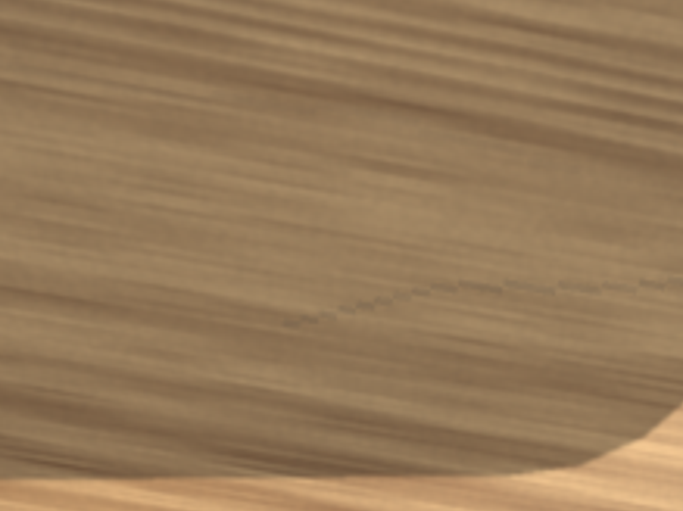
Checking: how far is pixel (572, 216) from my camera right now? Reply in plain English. The depth of pixel (572, 216) is 9.3 cm.
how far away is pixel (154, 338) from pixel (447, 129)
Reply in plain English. The distance from pixel (447, 129) to pixel (154, 338) is 2.7 cm.
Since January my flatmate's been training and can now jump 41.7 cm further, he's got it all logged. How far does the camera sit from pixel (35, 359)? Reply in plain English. Measured from the camera, pixel (35, 359) is 10.5 cm away.
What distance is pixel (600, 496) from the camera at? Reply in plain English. The range from the camera to pixel (600, 496) is 10.3 cm.
